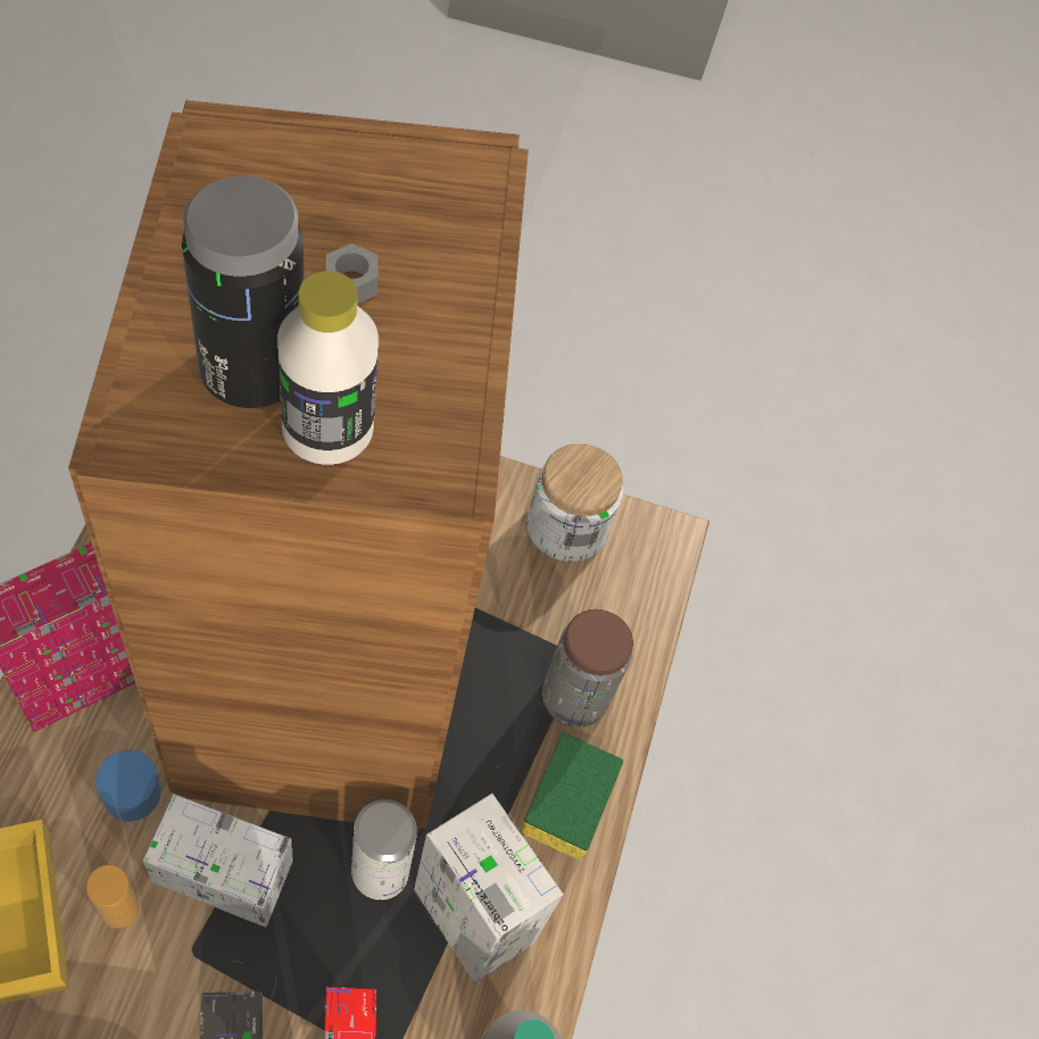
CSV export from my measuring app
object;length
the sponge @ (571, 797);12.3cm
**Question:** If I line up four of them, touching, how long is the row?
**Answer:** 49.2cm.

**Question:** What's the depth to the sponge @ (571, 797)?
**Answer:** 145.9cm.

